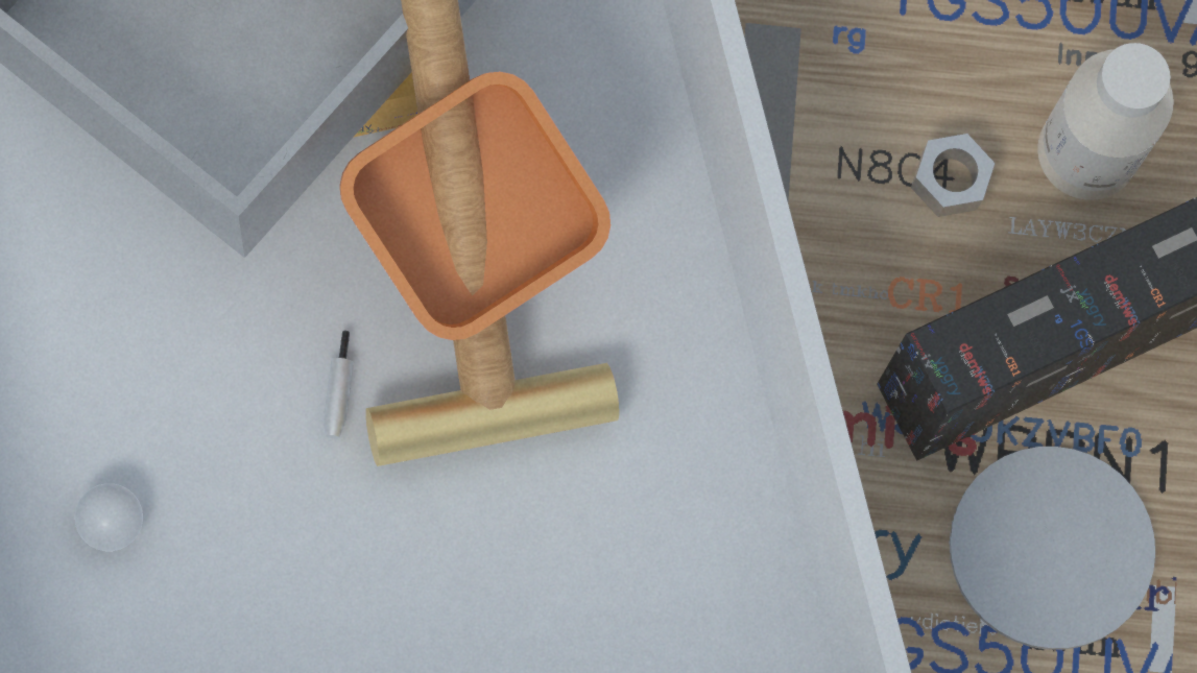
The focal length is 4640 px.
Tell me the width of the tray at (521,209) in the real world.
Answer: About 0.1m
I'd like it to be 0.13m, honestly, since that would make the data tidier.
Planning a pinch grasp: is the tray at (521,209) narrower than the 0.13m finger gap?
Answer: Yes
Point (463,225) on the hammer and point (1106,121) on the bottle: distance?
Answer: About 0.29m
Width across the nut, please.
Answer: About 0.03m
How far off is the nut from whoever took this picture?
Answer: About 2.12m
